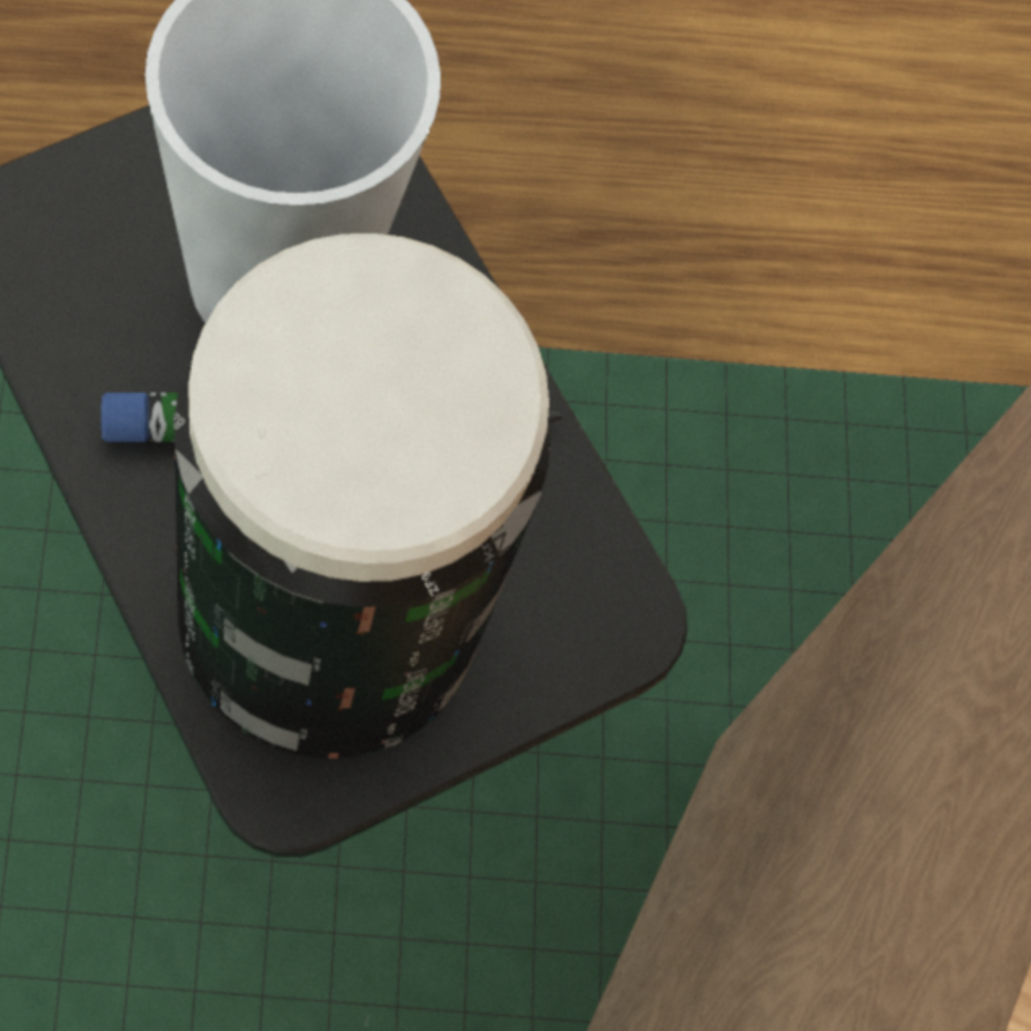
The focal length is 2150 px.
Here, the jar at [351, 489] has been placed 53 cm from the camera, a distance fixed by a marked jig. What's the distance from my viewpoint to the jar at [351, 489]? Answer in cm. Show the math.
Depth ≈ 53.0 cm (your figure)
So the depth is 53.0 cm.
